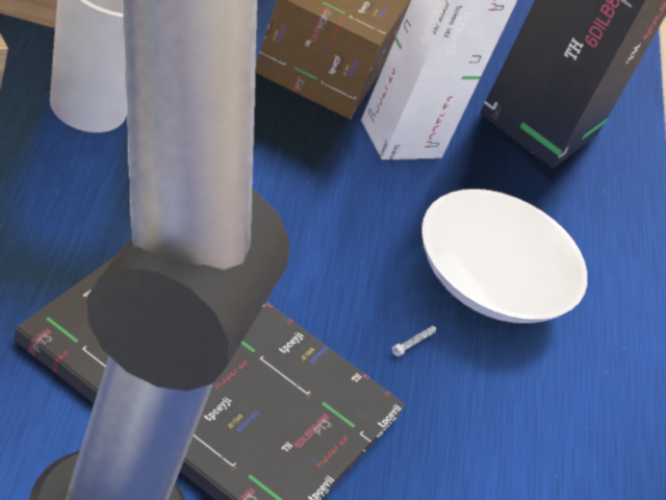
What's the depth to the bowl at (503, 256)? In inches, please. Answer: approximately 34.9 inches
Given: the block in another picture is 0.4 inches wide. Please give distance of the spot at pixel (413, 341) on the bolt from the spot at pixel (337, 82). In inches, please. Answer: approximately 8 inches
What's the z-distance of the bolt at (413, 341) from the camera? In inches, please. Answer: approximately 31.9 inches
